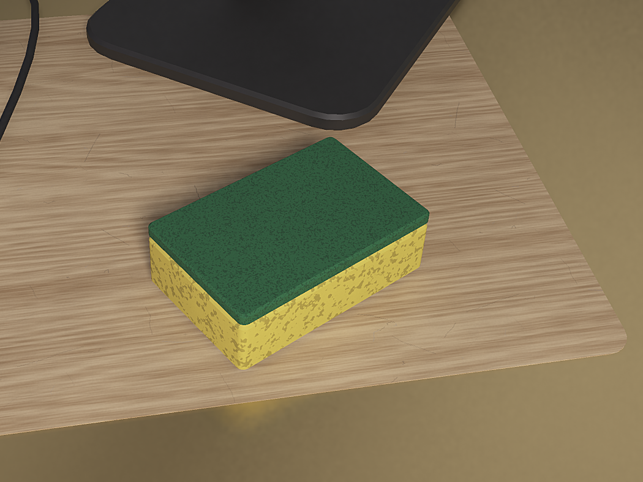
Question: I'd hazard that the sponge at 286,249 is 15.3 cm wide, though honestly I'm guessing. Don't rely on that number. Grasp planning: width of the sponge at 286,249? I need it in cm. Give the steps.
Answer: Depth ≈ 45.8 cm
Opposite edges: (248, 175), (332, 317)
Apparent span = √((332 - 248)² + (317 - 175)²) = 165 px
Focal length ≈ 1090 px
True span = depth · apparent span / focal length = 45.8 · 165 / 1090 = 6.9 cm
